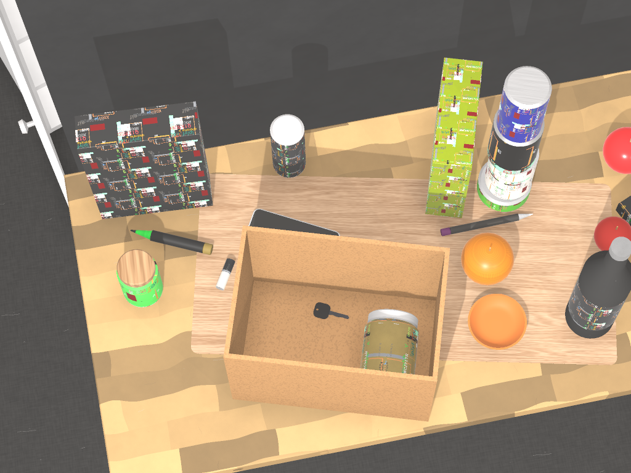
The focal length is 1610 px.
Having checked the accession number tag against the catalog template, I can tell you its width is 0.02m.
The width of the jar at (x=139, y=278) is 0.06m.
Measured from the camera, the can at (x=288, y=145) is 2.46m away.
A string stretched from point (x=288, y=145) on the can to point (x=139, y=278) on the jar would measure 0.3m.
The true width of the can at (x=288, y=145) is 0.05m.
